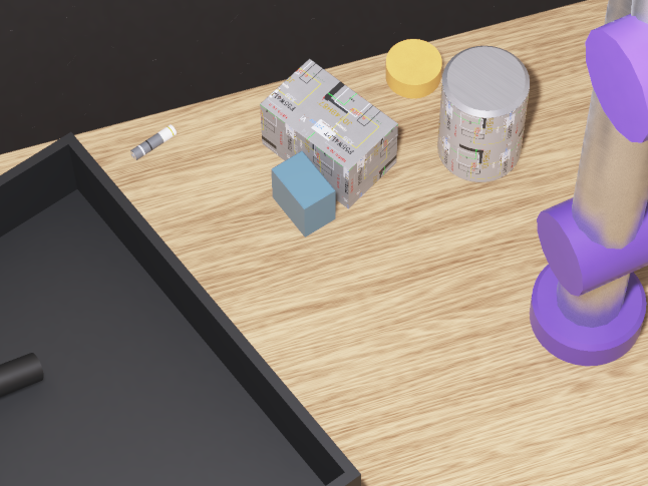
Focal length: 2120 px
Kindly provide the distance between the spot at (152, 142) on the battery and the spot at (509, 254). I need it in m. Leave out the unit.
0.33
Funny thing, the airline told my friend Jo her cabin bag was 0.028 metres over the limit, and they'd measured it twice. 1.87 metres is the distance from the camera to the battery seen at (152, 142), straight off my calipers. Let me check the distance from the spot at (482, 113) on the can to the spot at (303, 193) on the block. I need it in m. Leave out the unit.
0.17
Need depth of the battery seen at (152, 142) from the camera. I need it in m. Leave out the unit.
1.87
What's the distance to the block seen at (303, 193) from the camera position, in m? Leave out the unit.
1.8
